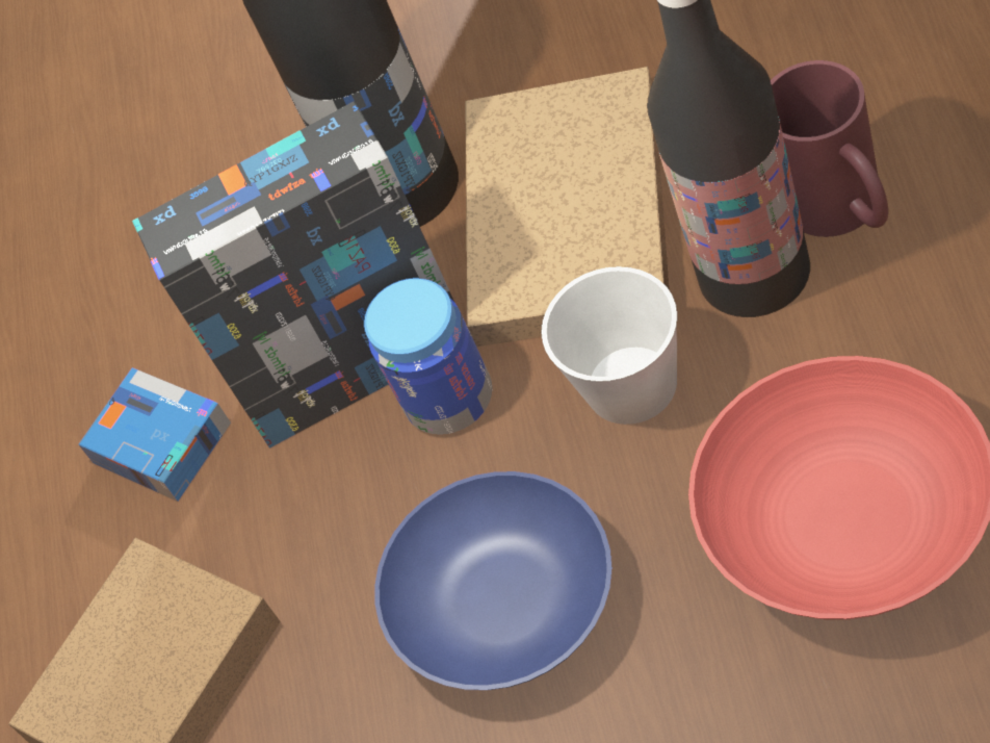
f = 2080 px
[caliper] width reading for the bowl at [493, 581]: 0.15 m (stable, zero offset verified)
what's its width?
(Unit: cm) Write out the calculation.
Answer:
True size ≈ 15.0 cm (as stated)
There's nothing to calculate: the width is 15.0 cm.
